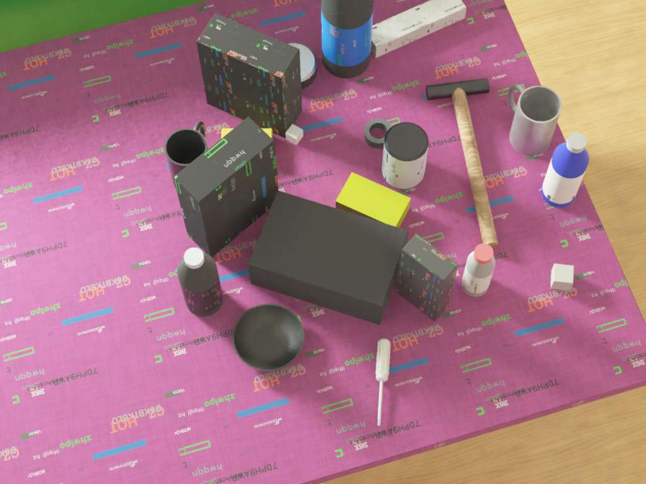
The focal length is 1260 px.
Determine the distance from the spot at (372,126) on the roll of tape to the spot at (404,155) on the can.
15 cm

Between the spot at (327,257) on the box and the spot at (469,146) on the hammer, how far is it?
35 cm

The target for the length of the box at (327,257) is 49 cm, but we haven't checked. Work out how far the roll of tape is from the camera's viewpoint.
221 cm

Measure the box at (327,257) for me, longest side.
23 cm

